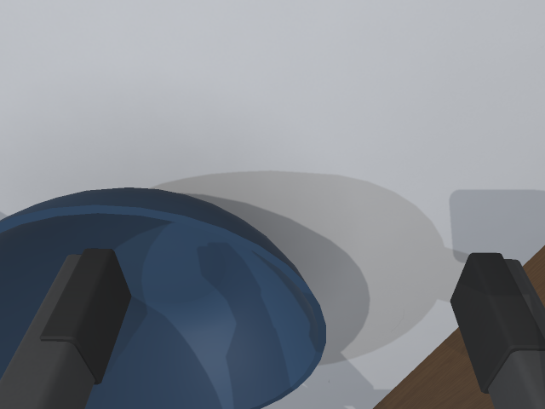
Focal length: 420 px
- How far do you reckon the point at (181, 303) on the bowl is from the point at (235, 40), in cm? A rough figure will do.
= 13
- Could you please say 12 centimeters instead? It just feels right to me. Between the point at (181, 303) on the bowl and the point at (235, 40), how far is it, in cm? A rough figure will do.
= 13
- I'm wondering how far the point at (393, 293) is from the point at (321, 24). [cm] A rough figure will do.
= 14
